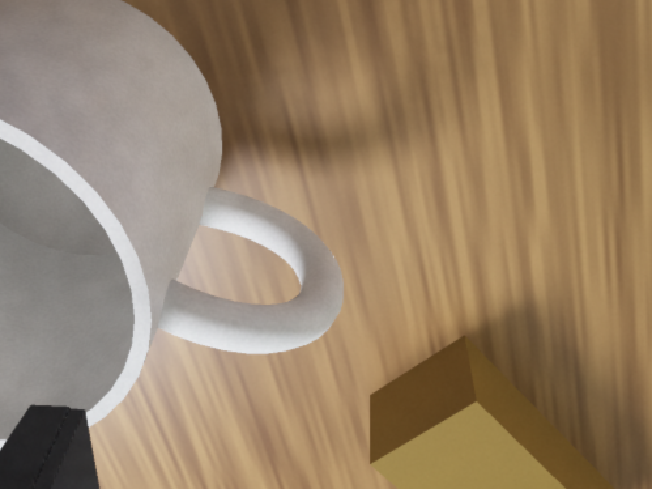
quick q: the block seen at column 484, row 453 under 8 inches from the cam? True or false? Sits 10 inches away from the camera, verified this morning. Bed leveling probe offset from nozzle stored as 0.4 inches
False
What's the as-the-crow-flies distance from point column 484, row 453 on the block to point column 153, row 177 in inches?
6 inches
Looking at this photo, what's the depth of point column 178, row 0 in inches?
8 inches
